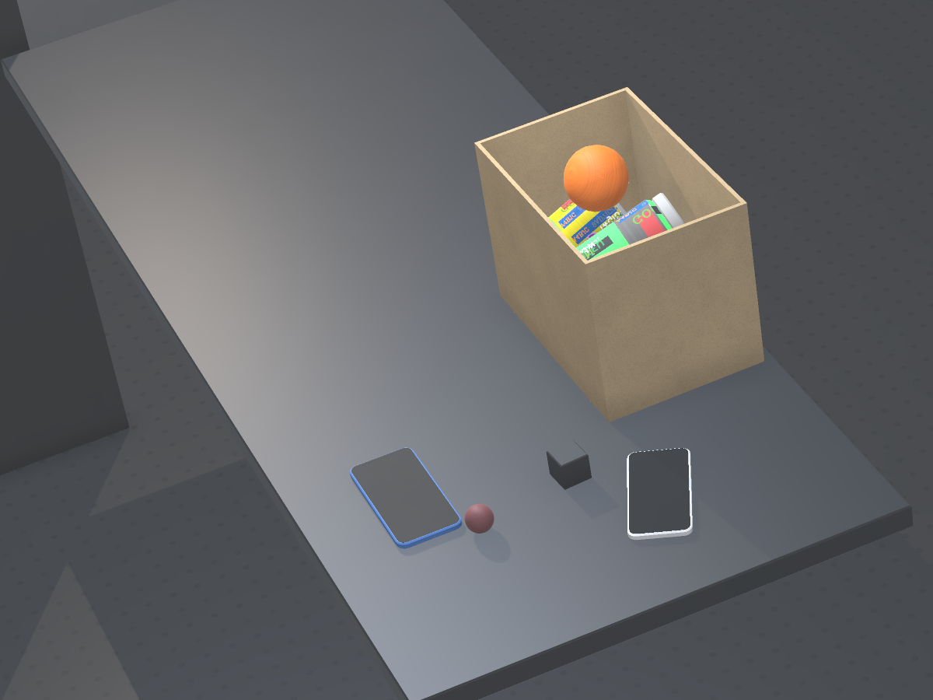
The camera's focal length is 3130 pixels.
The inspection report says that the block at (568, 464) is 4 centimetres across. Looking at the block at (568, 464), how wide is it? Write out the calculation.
Physical size = 4.0 cm (your figure)
Answer: 4.0 cm
